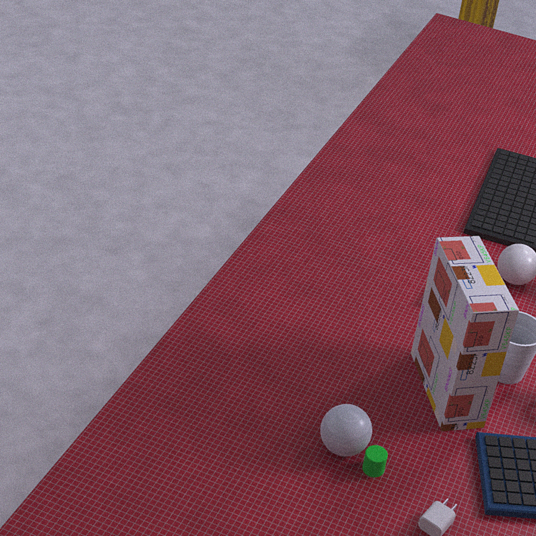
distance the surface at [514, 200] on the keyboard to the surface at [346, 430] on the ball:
71 centimetres
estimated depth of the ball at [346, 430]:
125 centimetres
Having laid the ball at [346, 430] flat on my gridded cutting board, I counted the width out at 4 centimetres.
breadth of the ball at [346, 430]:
4 centimetres
